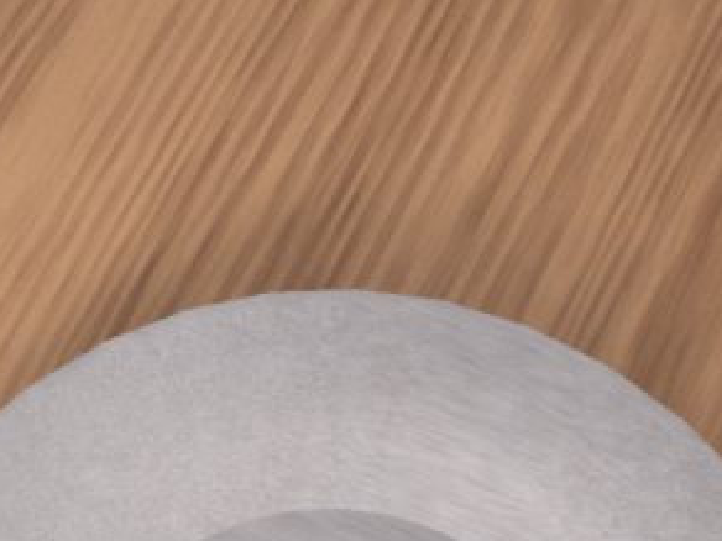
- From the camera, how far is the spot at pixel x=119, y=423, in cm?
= 25
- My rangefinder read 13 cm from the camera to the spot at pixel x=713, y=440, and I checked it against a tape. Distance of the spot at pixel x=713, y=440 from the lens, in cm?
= 13
